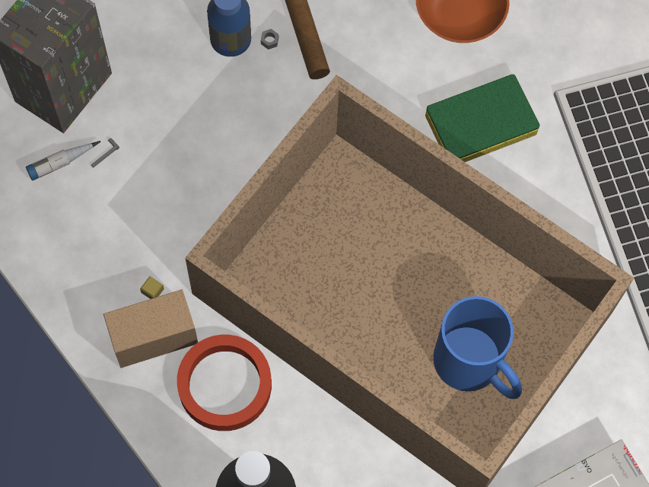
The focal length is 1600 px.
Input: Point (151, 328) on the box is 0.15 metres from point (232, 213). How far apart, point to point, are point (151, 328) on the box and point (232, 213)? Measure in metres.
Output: 0.15
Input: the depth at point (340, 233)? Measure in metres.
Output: 1.79
